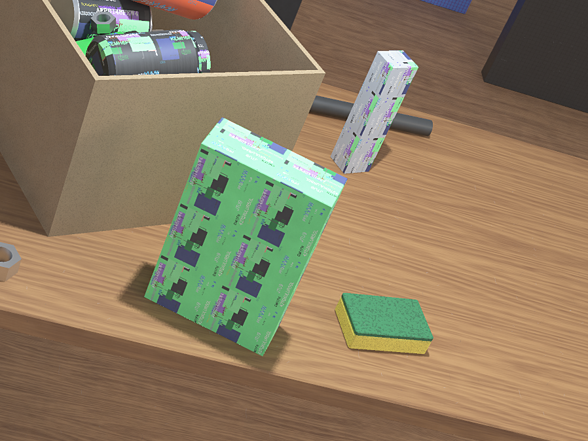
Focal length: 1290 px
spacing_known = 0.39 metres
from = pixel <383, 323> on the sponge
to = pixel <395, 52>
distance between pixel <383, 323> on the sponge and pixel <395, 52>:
0.39 metres.
